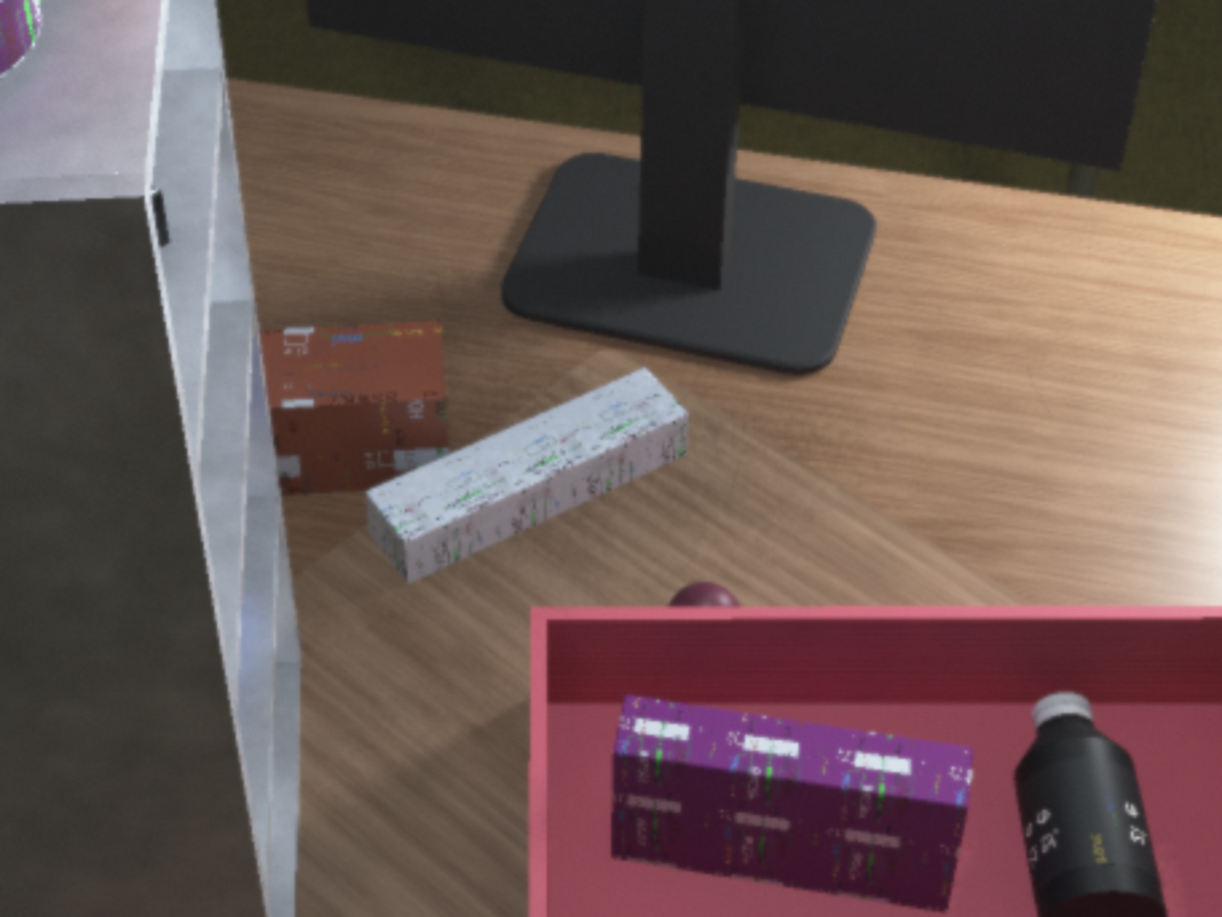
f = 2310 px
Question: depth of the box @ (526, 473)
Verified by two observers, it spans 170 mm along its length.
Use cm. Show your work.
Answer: Real size ≈ 17.0 cm (from the question)
Opposite edges: (379, 540), (679, 404)
Size in the image = √((679 − 379)² + (540 − 404)²) = 329 px
Distance = focal length × real size / size in the image = 2310 × 17.0 / 329 = 119.4 cm
